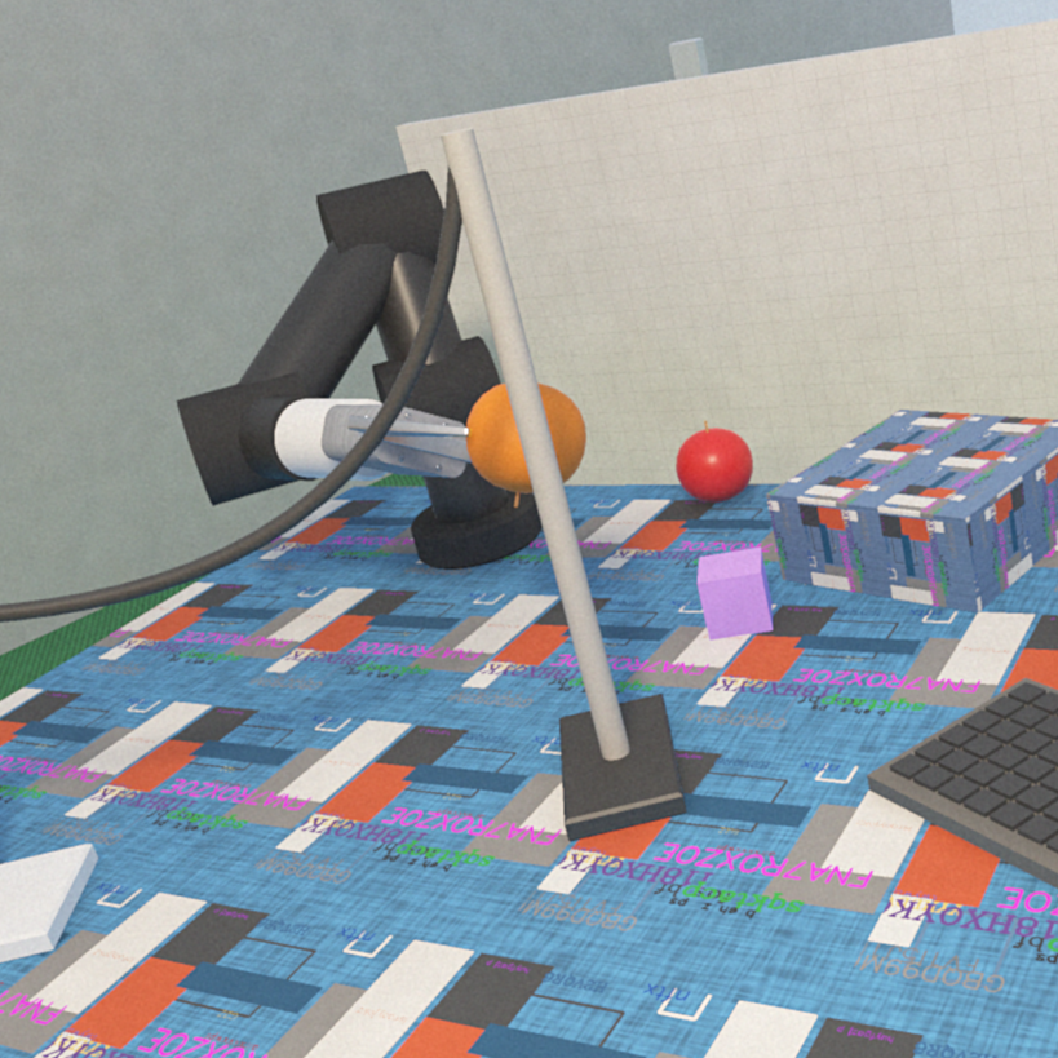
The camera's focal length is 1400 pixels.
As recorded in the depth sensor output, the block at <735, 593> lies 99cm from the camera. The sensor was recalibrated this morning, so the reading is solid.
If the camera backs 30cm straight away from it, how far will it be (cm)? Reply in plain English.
That would be 129cm.
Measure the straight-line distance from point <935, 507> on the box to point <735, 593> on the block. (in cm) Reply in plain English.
15.3cm
